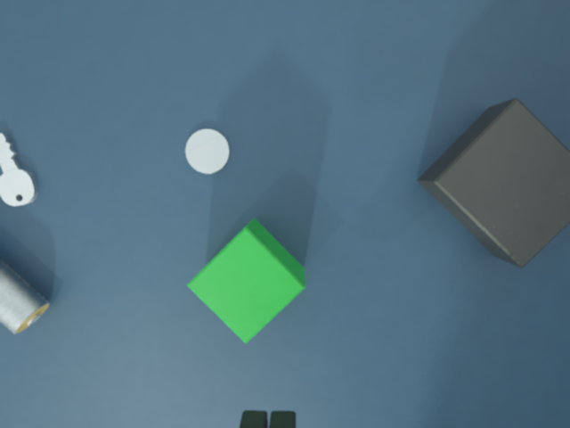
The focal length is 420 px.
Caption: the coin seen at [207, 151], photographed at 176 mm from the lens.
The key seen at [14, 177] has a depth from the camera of 178 mm.
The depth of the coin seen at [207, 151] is 176 mm.
